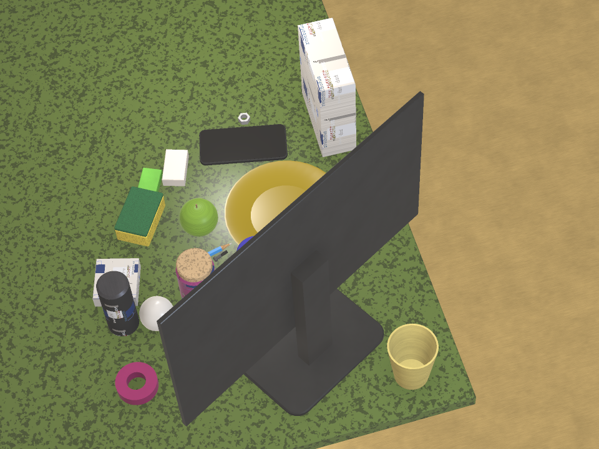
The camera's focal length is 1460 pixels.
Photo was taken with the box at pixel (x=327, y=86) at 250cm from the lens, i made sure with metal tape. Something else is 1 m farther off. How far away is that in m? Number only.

3.5

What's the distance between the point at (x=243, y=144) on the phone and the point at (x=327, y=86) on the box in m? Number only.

0.25

